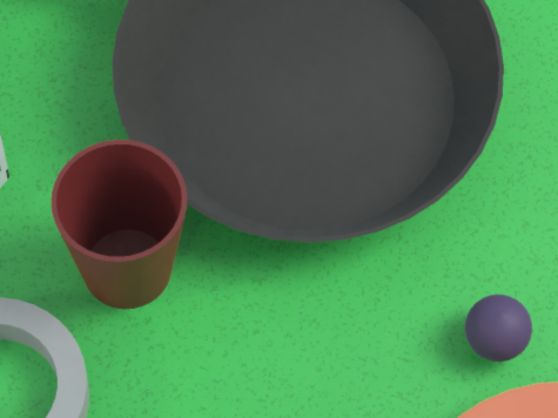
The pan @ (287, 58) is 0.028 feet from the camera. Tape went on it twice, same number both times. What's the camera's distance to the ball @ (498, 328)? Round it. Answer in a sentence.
I'd say 4 feet.
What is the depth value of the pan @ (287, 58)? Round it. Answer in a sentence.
0.028 feet can't be right. It looks like about 5 feet.
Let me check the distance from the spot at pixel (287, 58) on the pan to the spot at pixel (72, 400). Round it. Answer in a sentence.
They're about 1 foot apart.
